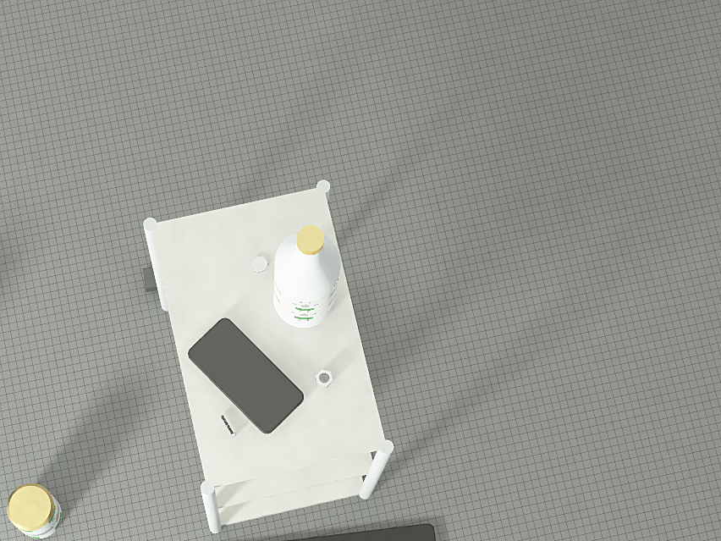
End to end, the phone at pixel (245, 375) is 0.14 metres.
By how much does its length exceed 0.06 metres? That would be 0.08 metres.
